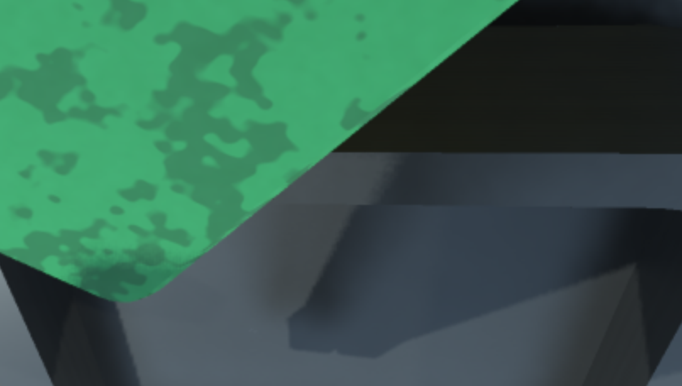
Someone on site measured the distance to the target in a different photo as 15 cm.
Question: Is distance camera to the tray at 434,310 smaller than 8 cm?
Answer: Nope

